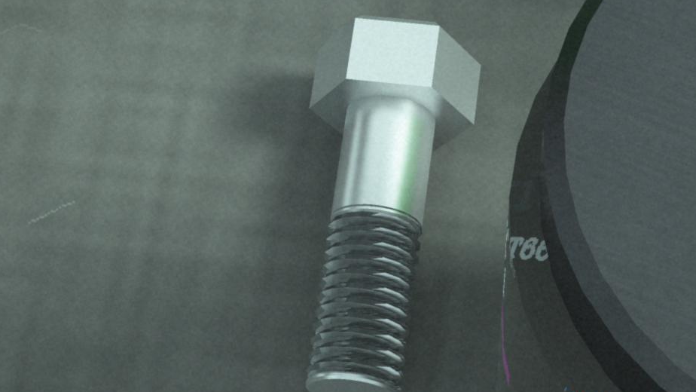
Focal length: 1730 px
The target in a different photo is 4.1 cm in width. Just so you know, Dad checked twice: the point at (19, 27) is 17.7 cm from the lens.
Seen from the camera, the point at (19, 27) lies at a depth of 17.7 cm.
